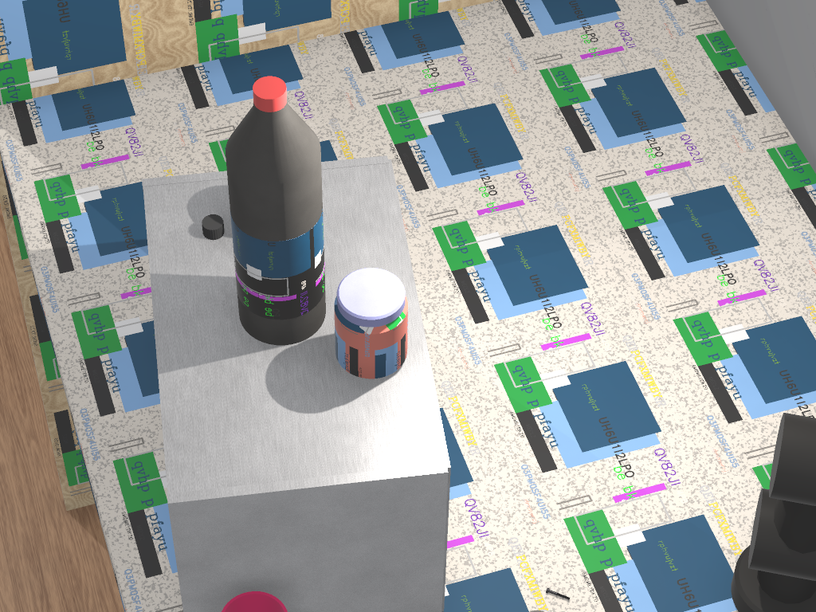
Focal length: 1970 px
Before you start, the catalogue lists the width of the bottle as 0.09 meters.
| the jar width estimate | 0.07 meters |
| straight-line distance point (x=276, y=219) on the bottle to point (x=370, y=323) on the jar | 0.14 meters |
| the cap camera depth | 2.15 meters |
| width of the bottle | 0.09 meters |
